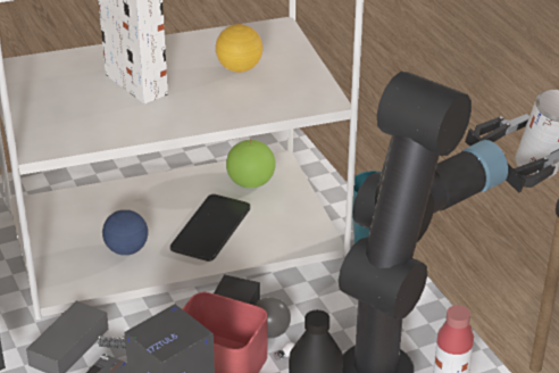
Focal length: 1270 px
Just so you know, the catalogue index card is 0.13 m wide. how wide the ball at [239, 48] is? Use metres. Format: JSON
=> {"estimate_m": 0.06}
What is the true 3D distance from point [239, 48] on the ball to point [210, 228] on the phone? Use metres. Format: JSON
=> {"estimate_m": 0.29}
